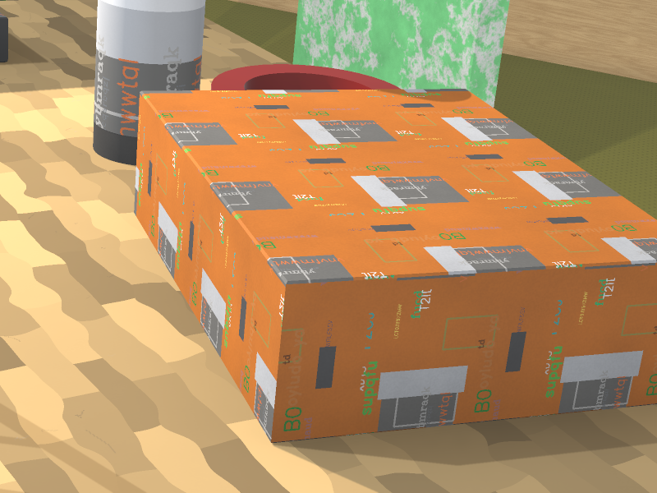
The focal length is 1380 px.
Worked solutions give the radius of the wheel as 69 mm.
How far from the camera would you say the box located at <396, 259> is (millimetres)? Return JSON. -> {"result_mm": 461}
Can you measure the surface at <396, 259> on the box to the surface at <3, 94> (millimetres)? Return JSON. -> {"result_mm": 393}
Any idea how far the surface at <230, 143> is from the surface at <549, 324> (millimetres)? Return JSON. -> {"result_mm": 156}
